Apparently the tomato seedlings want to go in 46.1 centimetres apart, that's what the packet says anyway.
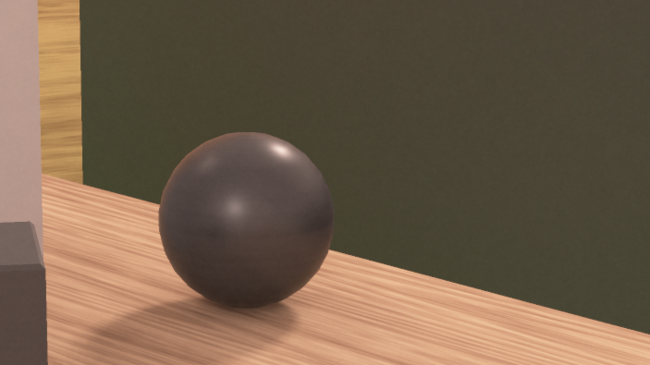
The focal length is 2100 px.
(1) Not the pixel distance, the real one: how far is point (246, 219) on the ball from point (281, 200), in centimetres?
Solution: 1.1 centimetres
